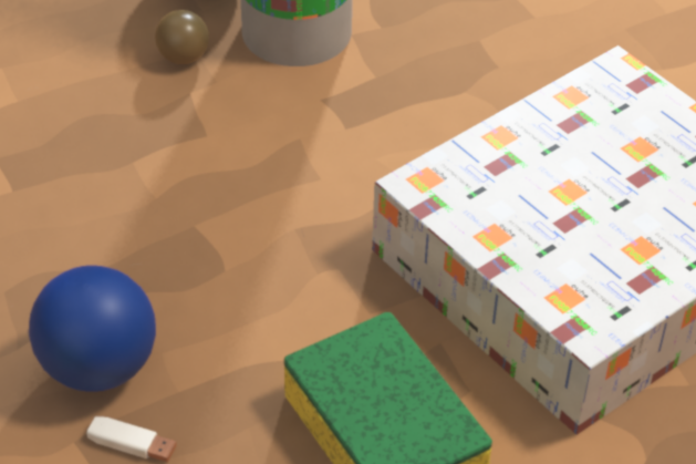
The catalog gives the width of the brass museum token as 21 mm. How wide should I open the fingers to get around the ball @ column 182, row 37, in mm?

About 35 mm.

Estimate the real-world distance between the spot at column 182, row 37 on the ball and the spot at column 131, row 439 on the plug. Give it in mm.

Estimated: 315 mm.

